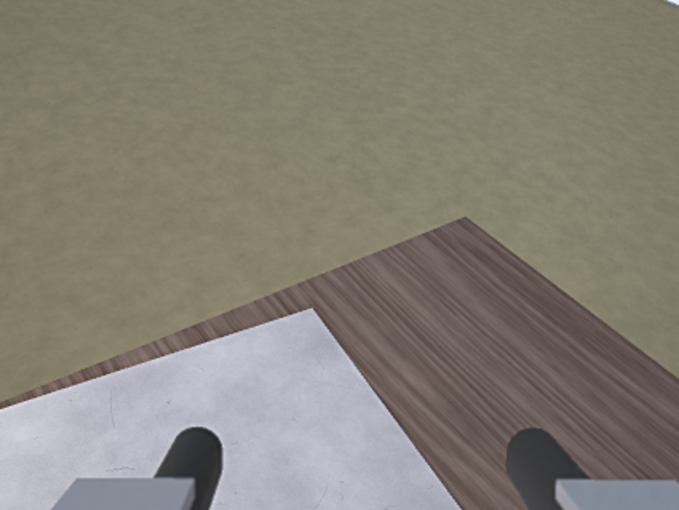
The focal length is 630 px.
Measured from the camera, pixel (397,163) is 227.5 centimeters away.
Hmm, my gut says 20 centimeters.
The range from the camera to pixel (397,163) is 227.5 centimeters.
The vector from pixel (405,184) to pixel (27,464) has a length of 182.9 centimeters.
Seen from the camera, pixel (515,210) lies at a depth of 215 centimeters.
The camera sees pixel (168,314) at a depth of 157.4 centimeters.
